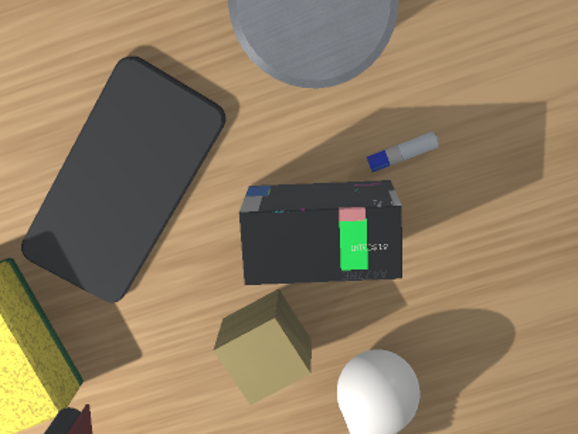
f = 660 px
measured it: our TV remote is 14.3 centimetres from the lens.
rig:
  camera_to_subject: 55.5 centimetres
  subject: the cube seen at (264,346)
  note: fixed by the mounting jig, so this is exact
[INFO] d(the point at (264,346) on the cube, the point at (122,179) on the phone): 18.5 centimetres
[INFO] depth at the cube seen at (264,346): 55.5 centimetres
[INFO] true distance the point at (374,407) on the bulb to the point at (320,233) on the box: 16.3 centimetres
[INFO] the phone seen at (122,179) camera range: 56.7 centimetres
